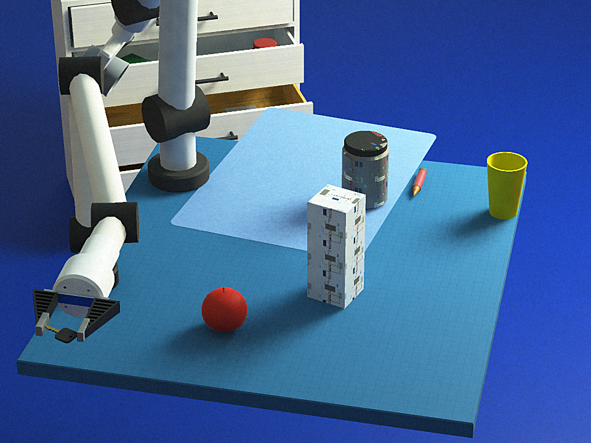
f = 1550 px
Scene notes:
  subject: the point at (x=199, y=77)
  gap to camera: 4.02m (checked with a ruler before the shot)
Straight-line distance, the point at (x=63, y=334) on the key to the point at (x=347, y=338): 0.59m.
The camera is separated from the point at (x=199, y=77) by 4.02m.
